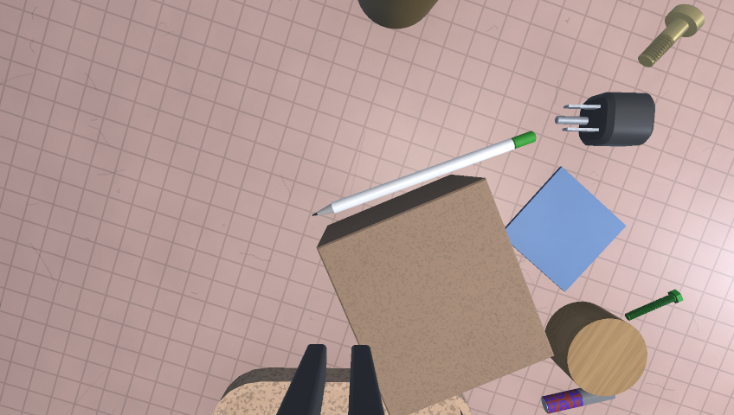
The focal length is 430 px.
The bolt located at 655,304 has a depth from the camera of 27.5 cm.
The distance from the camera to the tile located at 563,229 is 27.1 cm.
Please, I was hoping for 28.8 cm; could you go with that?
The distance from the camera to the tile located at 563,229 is 27.1 cm.
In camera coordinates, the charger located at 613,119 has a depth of 23.4 cm.
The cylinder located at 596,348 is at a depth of 25 cm.
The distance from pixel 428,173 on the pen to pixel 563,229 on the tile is 9.2 cm.
